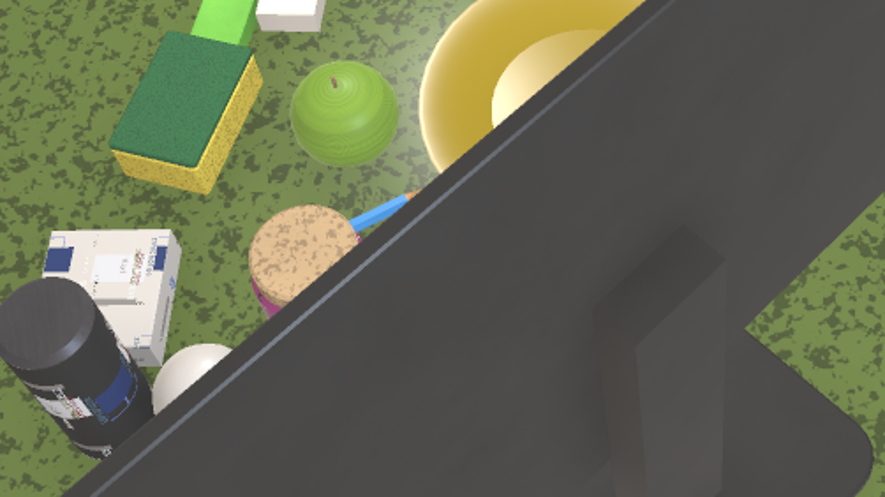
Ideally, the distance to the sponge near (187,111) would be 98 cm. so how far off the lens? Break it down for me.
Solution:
Real size ≈ 6.8 cm
Endpoints: (138, 86), (235, 135)
Apparent size = √((235 − 138)² + (135 − 86)²) = 109 px
Focal length ≈ 1670 px
Depth = focal length × real size ÷ apparent size = 1670 × 6.8 ÷ 109 = 104.2 cm
